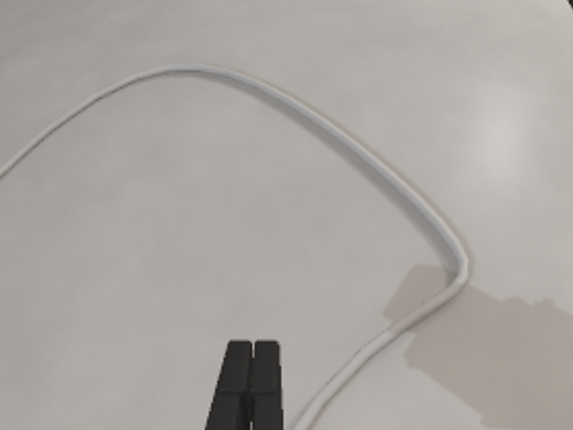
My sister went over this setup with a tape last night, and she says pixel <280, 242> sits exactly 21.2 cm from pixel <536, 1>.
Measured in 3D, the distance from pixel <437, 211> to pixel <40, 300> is 14.1 cm.
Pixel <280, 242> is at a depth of 15.7 cm.
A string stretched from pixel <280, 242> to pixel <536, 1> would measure 21.2 cm.
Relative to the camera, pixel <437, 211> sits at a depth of 15.6 cm.
